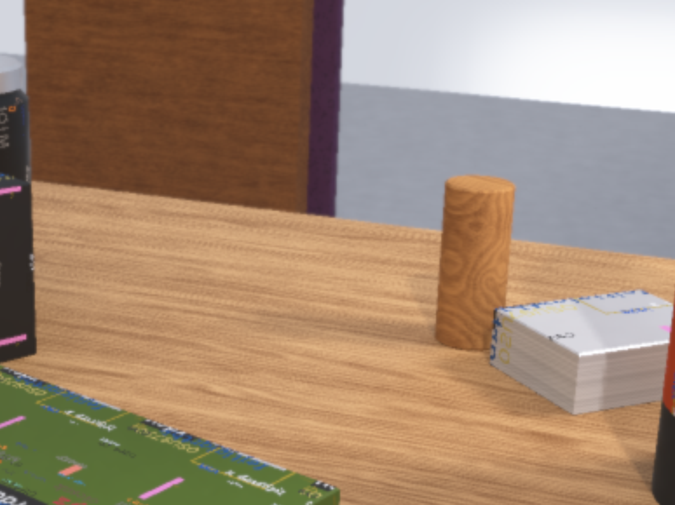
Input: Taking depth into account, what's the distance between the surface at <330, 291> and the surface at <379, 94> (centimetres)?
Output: Just about 442.2 cm.
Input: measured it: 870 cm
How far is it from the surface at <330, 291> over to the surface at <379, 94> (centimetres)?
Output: Based on your figure, 870 cm.
